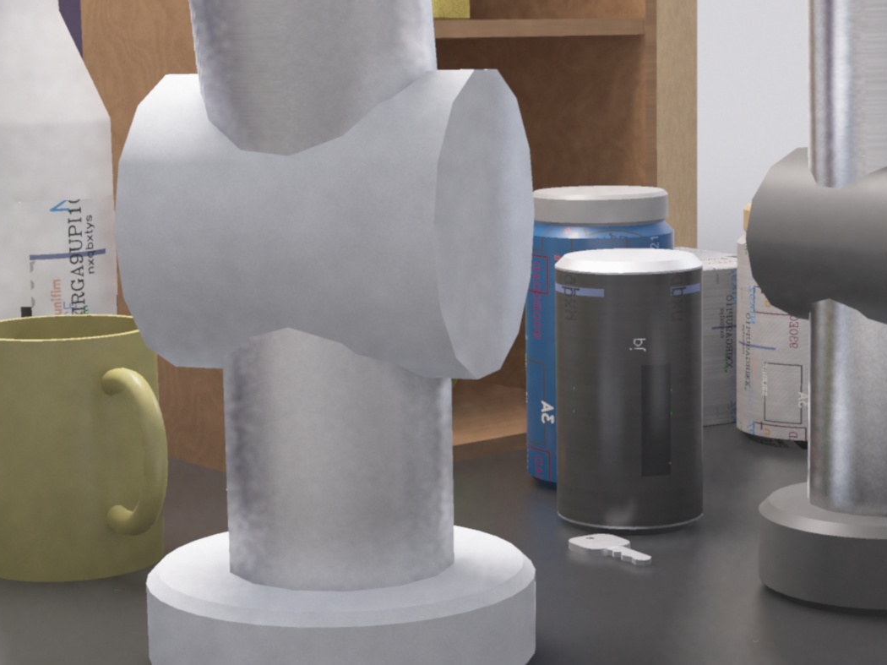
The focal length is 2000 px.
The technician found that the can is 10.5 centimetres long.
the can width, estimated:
5.3 centimetres
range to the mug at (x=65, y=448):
67.9 centimetres
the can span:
10.5 centimetres
